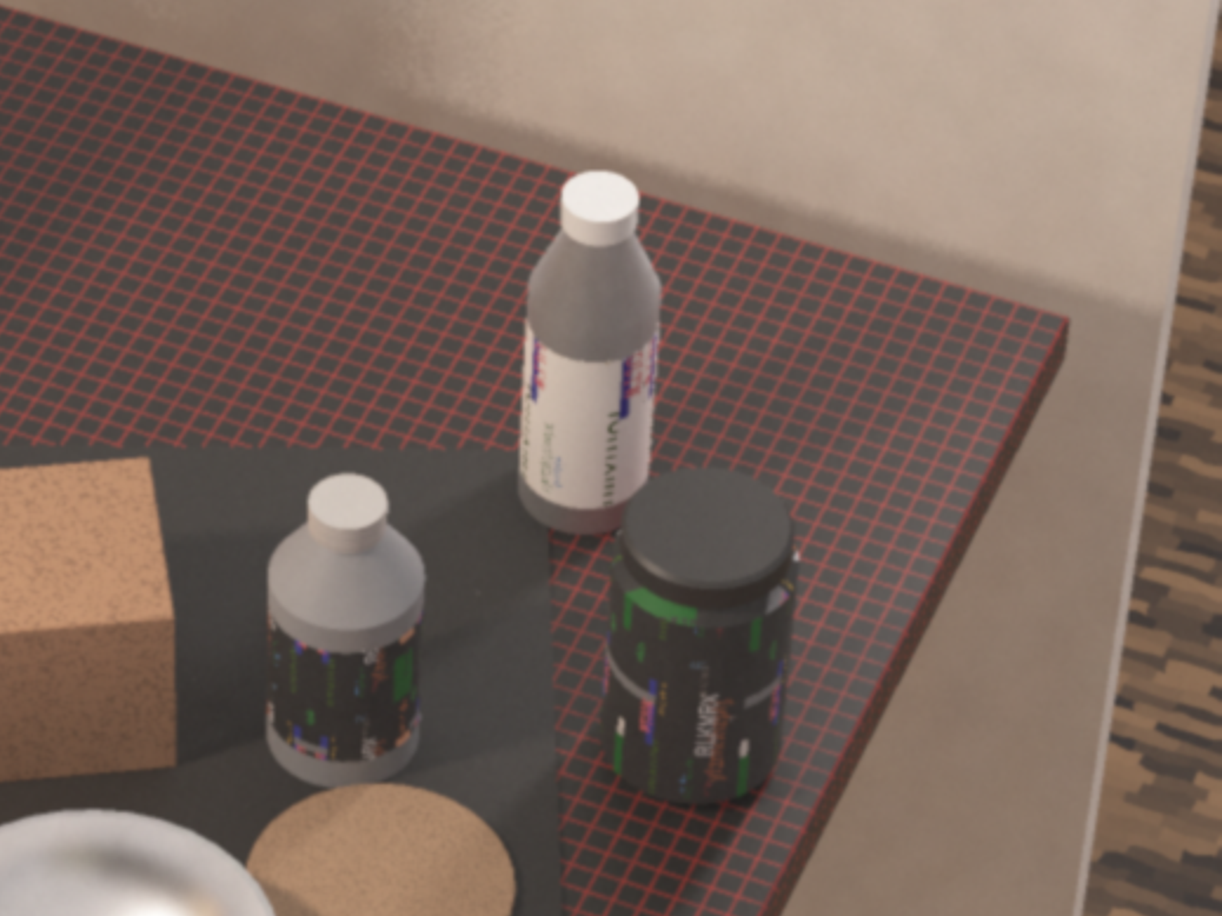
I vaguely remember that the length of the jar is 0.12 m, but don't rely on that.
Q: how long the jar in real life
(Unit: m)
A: Around 0.14 m
